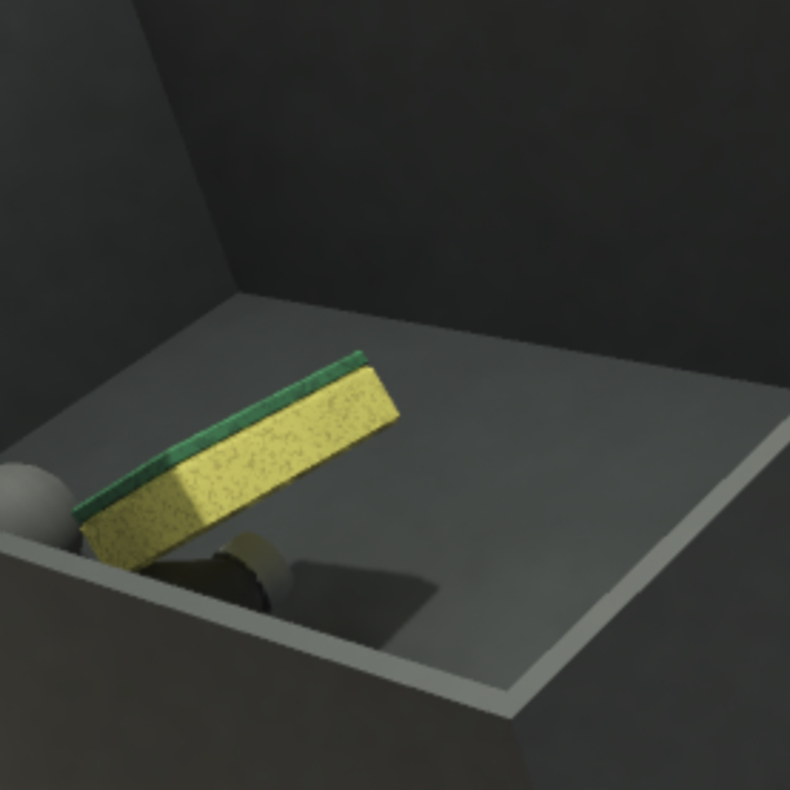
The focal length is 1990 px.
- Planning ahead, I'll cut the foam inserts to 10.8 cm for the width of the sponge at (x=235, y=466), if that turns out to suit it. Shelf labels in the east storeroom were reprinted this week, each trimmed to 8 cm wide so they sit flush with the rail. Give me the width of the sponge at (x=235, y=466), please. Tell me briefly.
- Roughly 2.9 cm.
